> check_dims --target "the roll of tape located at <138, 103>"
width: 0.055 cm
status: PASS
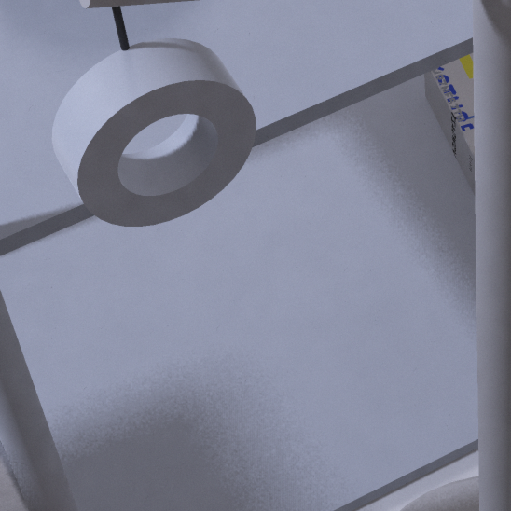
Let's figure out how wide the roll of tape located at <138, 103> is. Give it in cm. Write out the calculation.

0.055 cm can't be right, so I'll go by the picture.
Depth ≈ 56.1 cm
Edges: (72, 185), (232, 79)
Span in the image = sqrt((232 - 72)^2 + (185 - 79)^2) = 192 px
Focal length ≈ 1940 px
True span = depth * span in the image / focal length = 56.1 * 192 / 1940 = 5.6 cm
